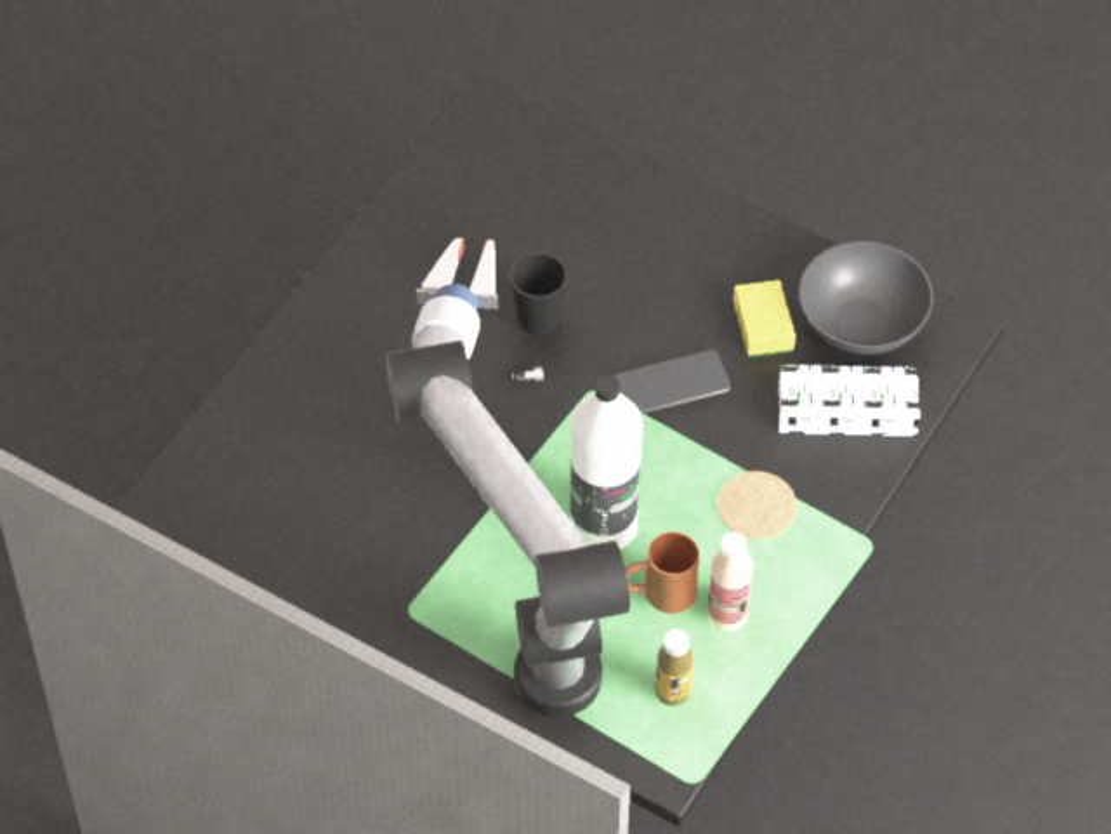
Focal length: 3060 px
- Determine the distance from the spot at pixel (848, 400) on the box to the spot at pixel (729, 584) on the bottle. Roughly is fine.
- 0.4 meters
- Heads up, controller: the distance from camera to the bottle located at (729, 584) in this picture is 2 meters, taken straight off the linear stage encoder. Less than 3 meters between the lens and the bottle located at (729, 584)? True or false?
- true
